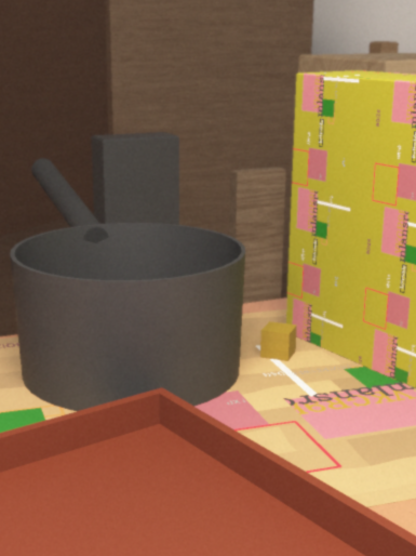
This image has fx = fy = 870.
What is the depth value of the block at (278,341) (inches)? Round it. About 27 inches.
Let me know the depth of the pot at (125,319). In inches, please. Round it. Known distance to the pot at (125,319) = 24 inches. 24 inches.
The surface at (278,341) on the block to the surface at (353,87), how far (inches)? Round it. About 8 inches.
